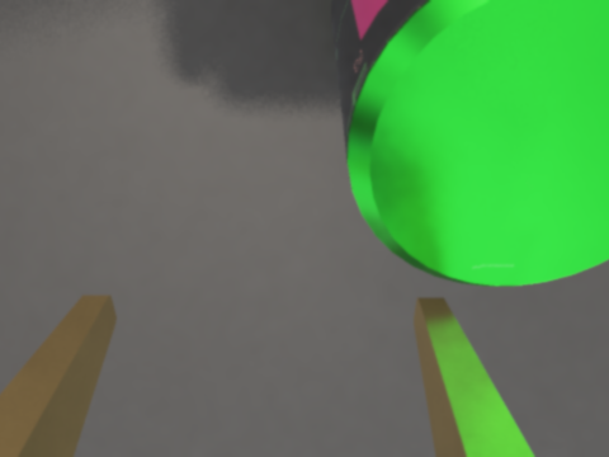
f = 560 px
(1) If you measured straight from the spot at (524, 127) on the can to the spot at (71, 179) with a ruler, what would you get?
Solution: ~0.195 m
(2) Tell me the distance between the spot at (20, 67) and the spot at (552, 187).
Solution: ~0.192 m
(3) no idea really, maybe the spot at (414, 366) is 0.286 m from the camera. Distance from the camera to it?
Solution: ~0.311 m
